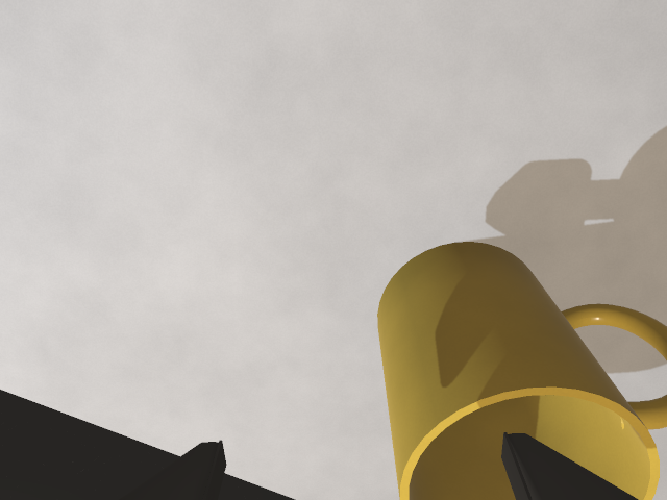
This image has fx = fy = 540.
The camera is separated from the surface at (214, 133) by 25 cm.
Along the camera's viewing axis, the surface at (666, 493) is 34 cm out.
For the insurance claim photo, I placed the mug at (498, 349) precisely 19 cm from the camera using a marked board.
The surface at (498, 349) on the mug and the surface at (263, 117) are 15 cm apart.
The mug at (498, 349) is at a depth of 19 cm.
